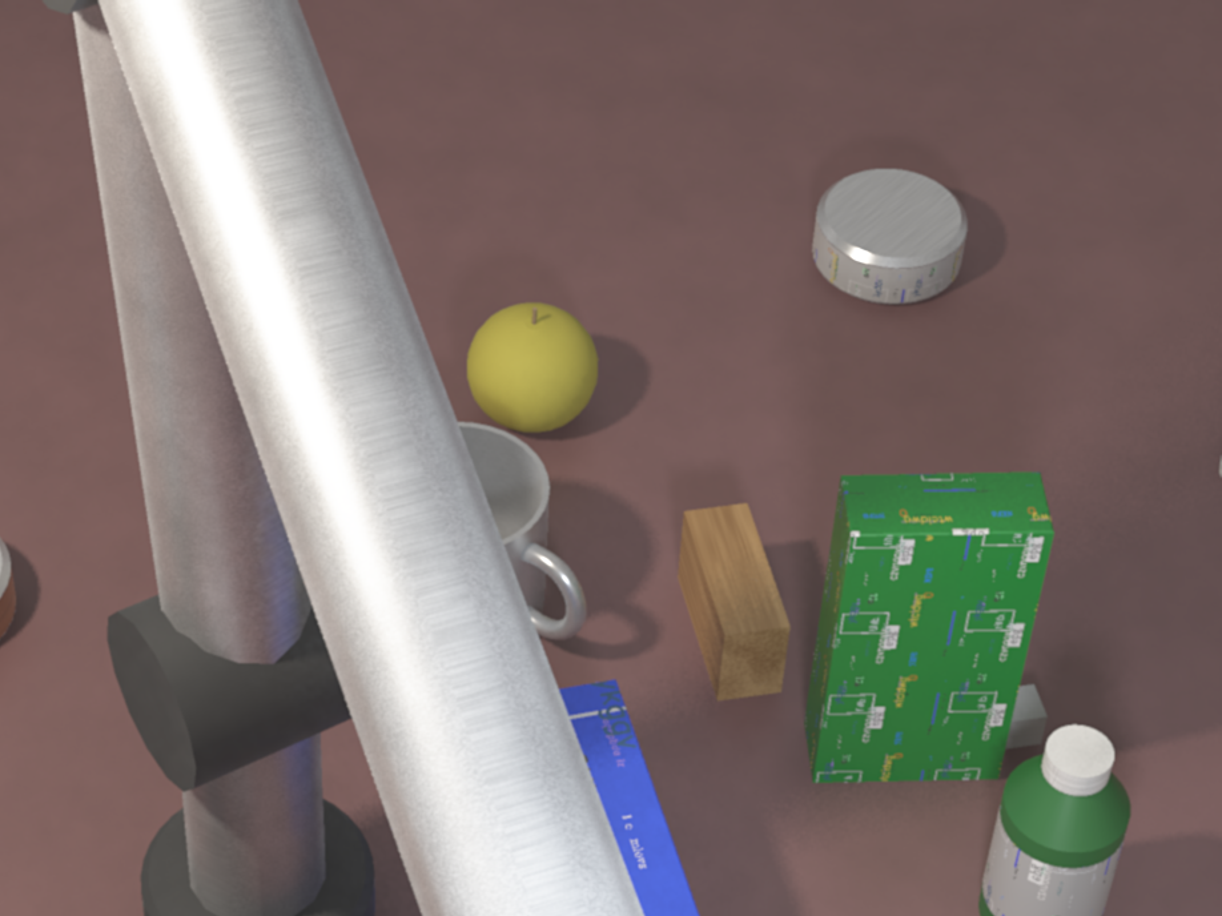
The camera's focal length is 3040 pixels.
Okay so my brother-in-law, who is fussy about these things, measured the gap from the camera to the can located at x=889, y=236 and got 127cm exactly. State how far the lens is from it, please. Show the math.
Distance from the camera = 127.0 cm (your figure)
There's nothing to calculate: the depth is 127.0 cm.
